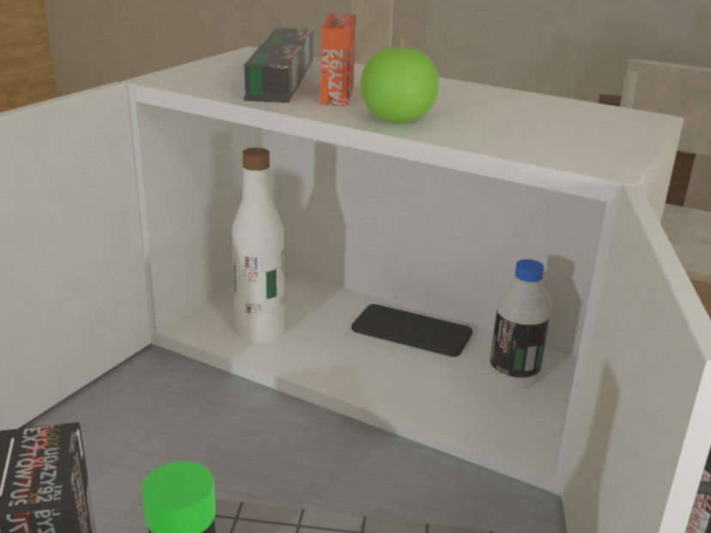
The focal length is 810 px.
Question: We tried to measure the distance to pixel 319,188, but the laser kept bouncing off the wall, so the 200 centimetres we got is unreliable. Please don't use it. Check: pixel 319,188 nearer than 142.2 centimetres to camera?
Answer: Yes

